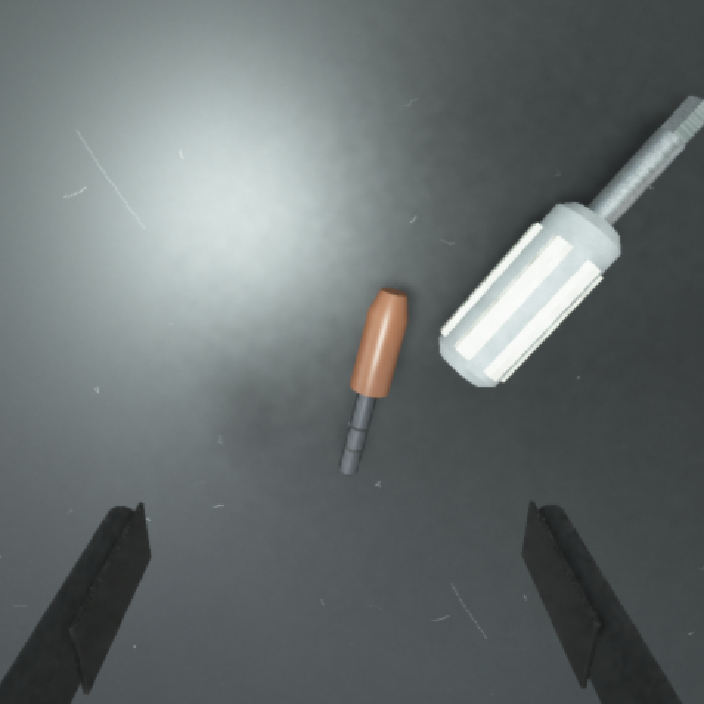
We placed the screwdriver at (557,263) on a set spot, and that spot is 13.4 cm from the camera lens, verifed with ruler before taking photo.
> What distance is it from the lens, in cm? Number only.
13.4
